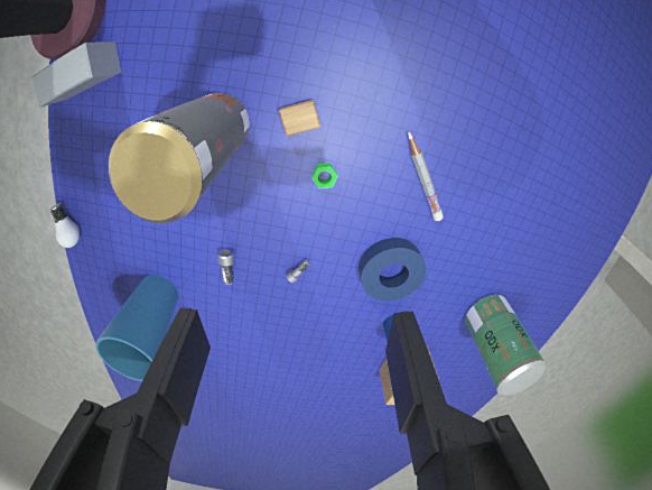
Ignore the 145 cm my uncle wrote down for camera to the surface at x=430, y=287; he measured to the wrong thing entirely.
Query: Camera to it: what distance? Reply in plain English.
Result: That's 35.3 cm.
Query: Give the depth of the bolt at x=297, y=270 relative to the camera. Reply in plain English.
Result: Maybe 31.6 cm.
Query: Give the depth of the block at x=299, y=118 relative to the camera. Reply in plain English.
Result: Its depth is about 22.8 cm.
